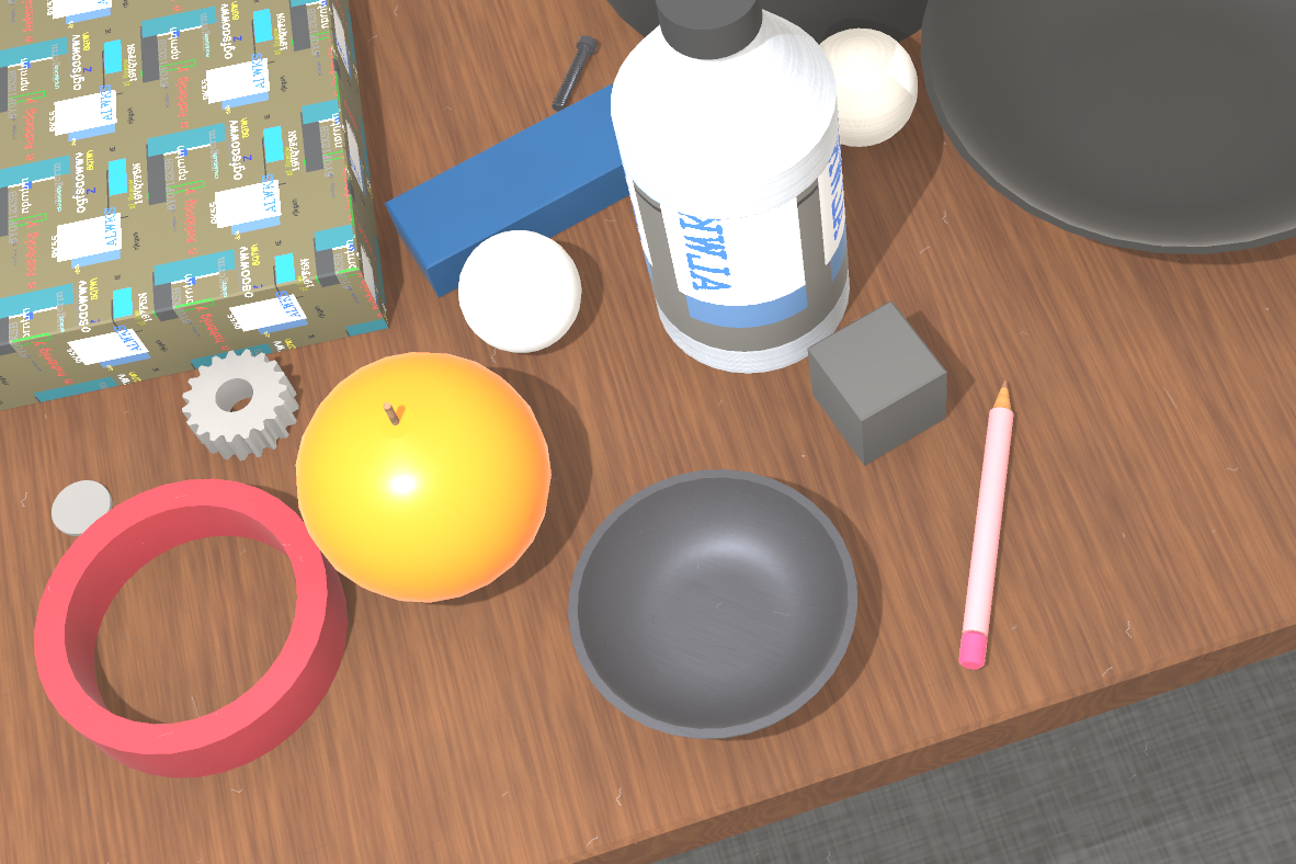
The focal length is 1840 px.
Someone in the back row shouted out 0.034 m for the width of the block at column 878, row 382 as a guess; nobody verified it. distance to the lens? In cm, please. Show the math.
Actual span ≈ 4.2 cm
Opposite edges: (825, 412), (929, 351)
Apparent span = sqrt((929 - 825)^2 + (412 - 351)^2) = 121 px
Distance from the camera = focal length * actual span / apparent span = 1840 * 4.2 / 121 = 63.9 cm
